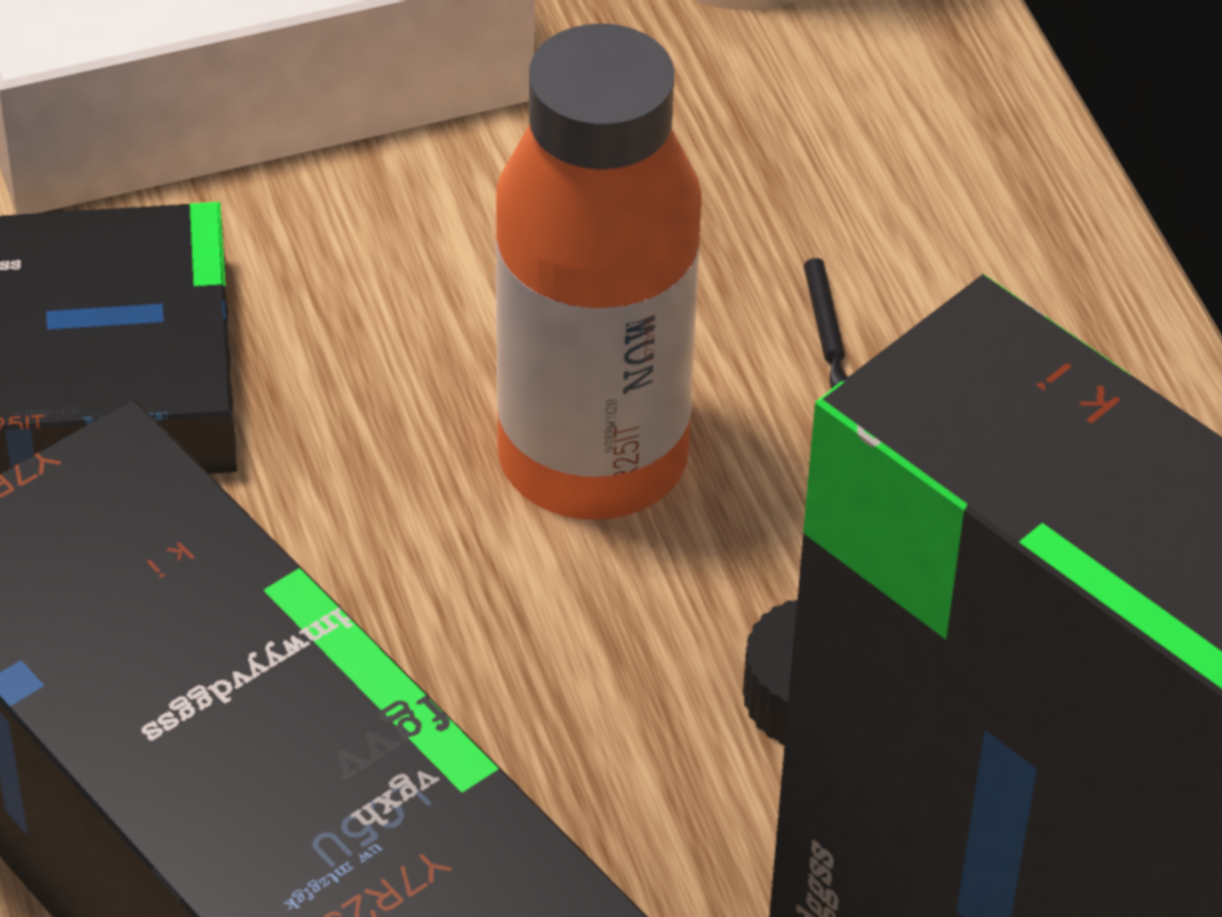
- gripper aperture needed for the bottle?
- about 4.3 cm
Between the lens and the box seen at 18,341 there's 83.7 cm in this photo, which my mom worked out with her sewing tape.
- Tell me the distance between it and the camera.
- 83.7 cm
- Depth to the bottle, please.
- about 77.4 cm
